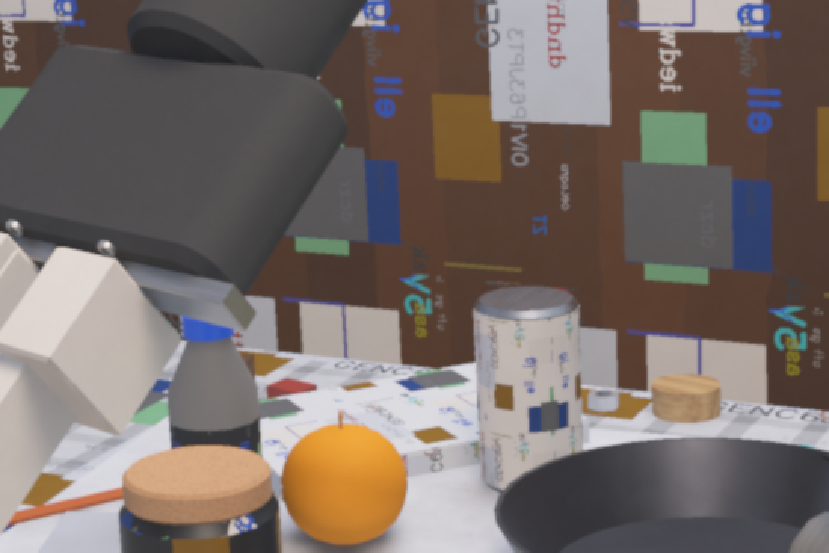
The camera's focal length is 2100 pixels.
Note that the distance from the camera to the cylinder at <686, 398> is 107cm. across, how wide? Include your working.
Depth = 107.0 cm (from the question)
Endpoints: (653, 398), (719, 398)
Apparent size = 719 − 653 = 66 px
True size = depth × apparent size ÷ focal length = 107.0 × 66 ÷ 2100 = 3.4 cm
